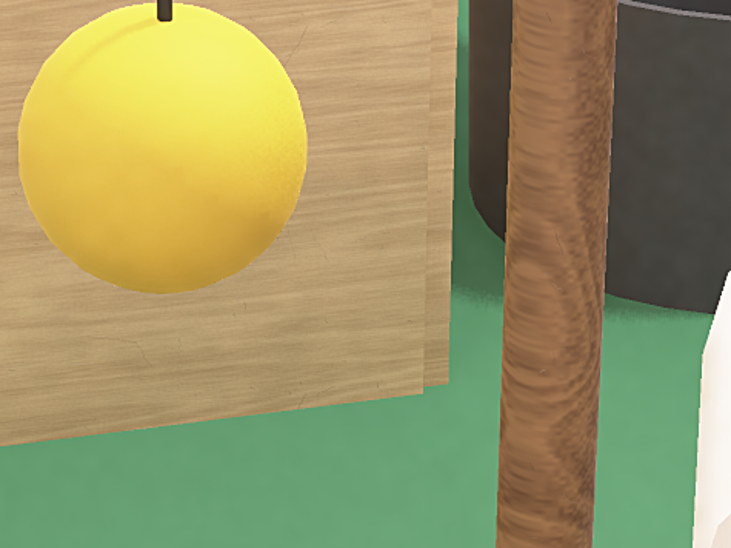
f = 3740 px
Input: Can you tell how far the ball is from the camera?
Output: 704 mm.
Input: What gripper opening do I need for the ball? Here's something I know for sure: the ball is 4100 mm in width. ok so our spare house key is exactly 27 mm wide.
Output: About 55 mm, going by the photo. Is 4100 mm a typo?
